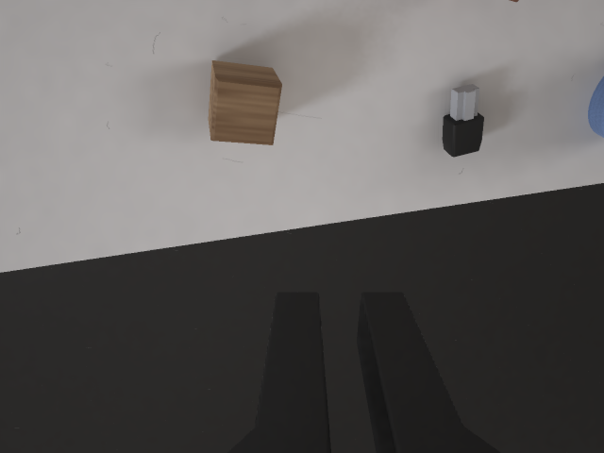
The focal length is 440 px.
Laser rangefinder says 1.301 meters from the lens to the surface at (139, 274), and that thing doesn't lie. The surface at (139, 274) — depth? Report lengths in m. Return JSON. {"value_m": 1.301}
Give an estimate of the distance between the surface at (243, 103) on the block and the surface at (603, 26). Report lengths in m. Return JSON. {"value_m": 0.191}
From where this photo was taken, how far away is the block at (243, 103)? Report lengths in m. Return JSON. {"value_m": 0.182}
